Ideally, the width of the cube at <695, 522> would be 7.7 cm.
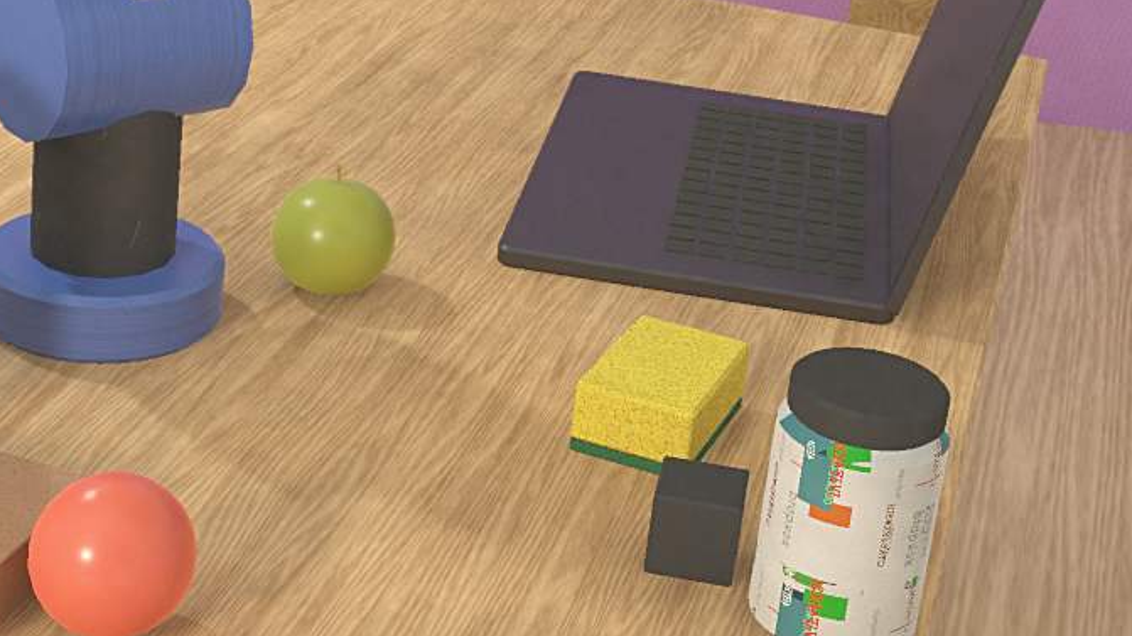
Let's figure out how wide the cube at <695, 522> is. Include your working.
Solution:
Depth ≈ 91.9 cm
Opposite edges: (652, 513), (739, 528)
Size in pixels = √((739 − 652)² + (528 − 513)²) = 88 px
Focal length ≈ 2210 px
Physical size = depth × size in pixels ÷ focal length = 91.9 × 88 ÷ 2210 = 3.7 cm
